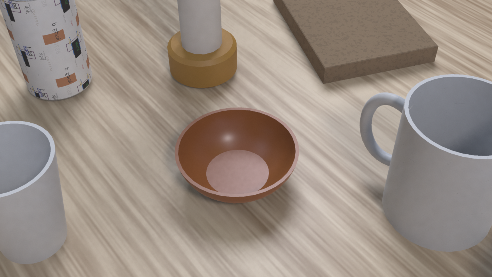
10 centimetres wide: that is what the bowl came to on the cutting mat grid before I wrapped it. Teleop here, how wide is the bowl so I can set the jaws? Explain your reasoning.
Actual size = 10.0 cm (your figure)
No estimate is needed, so the answer is 10.0 cm.
